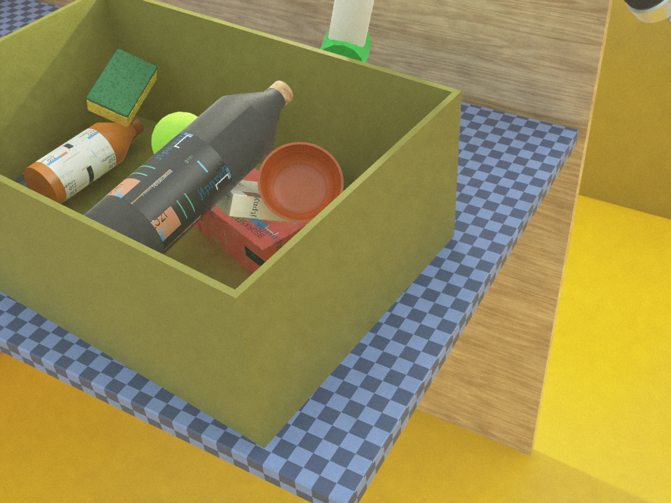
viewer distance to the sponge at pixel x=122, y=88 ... 117cm
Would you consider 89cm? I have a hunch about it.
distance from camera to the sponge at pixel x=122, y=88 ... 117cm
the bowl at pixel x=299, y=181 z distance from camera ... 98cm
